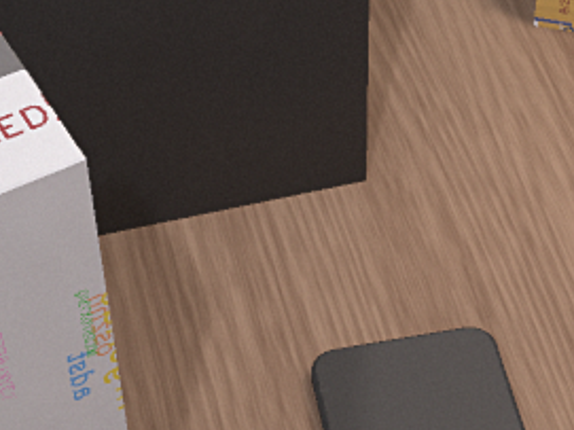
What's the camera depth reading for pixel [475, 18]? 806 mm
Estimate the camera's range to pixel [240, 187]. 722 mm
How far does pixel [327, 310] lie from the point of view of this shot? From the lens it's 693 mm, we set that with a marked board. 693 mm
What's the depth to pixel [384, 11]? 809 mm
